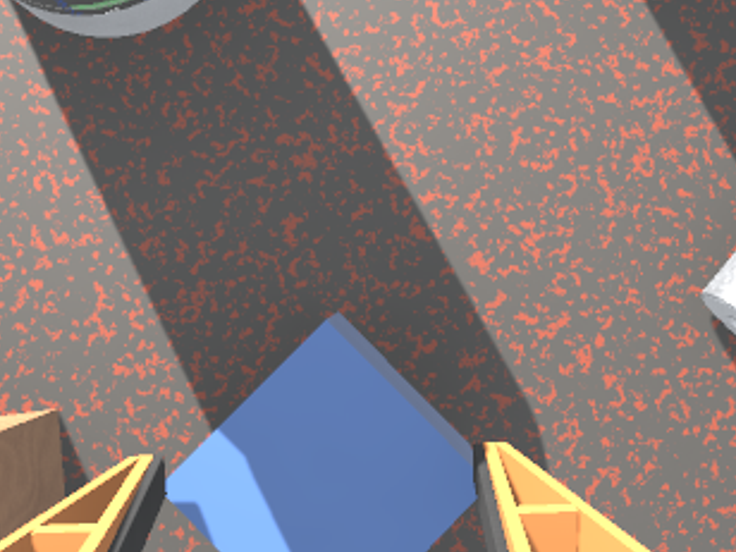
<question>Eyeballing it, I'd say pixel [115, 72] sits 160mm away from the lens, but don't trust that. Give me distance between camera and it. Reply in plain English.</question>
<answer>About 179mm from the camera.</answer>
